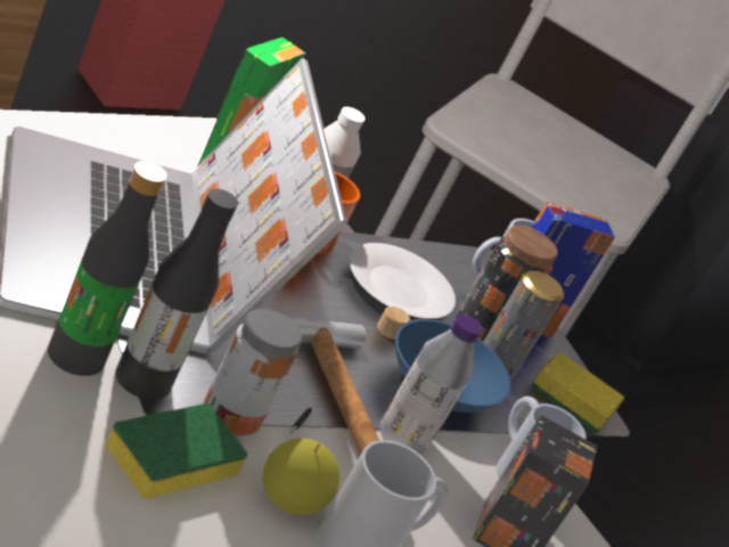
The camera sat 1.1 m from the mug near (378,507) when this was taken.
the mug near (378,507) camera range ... 1.1 m
